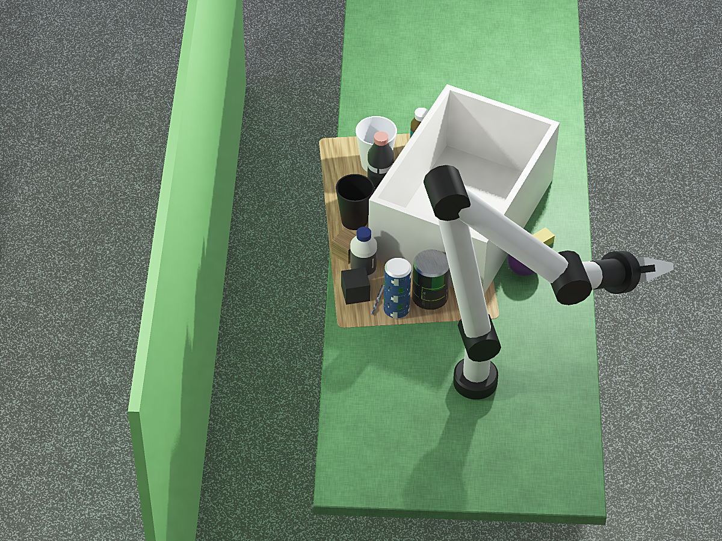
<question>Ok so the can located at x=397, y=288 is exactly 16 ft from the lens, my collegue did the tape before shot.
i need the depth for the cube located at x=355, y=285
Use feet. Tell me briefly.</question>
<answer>16.3 ft.</answer>
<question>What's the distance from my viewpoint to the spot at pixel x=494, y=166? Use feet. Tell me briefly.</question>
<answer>That's 17.5 ft.</answer>
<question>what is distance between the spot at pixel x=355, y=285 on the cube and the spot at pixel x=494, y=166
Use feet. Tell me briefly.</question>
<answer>It comes to 2.1 ft.</answer>
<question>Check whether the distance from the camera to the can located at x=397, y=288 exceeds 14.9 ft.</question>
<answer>yes</answer>
